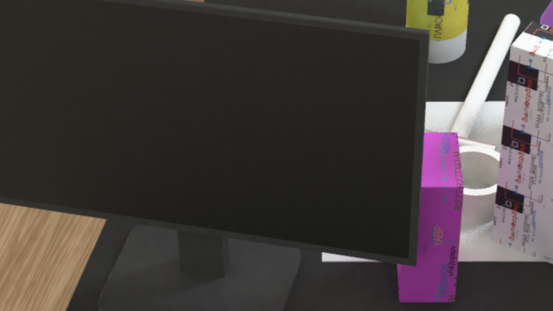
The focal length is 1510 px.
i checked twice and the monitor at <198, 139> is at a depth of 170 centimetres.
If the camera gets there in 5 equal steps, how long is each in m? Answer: 0.34 meters
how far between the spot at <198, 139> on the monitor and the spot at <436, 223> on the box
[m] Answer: Approximately 0.29 meters
